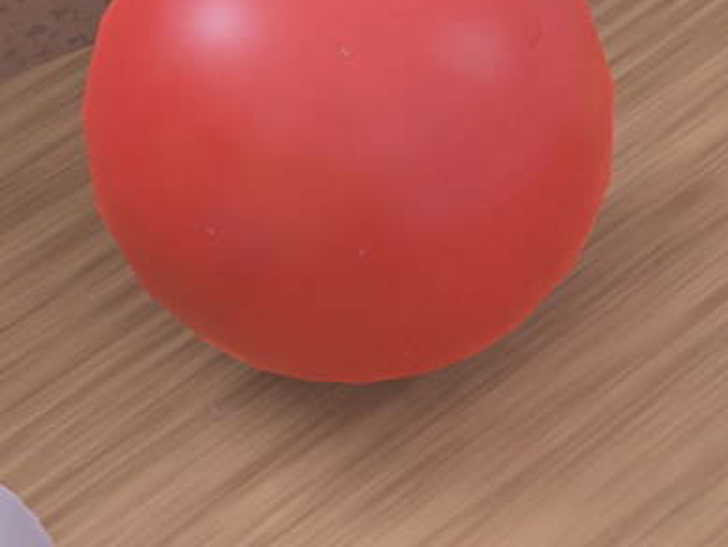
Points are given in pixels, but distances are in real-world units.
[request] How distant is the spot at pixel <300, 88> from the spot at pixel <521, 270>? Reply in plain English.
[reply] From the spot at pixel <521, 270> to the spot at pixel <300, 88> it is 36 millimetres.
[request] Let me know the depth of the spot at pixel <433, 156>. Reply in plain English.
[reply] The camera sees the spot at pixel <433, 156> at a depth of 346 millimetres.
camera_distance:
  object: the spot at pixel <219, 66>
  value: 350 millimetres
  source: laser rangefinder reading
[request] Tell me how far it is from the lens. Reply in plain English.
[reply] The spot at pixel <219, 66> has a depth from the camera of 350 millimetres.
